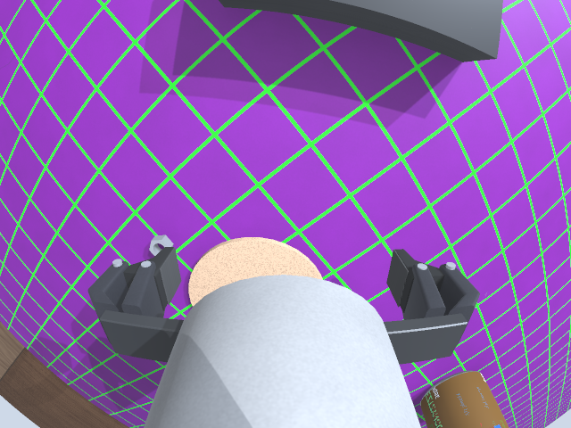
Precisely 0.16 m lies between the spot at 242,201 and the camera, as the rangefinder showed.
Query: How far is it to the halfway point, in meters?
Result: 0.08 m
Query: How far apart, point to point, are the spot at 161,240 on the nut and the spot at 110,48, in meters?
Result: 0.117 m
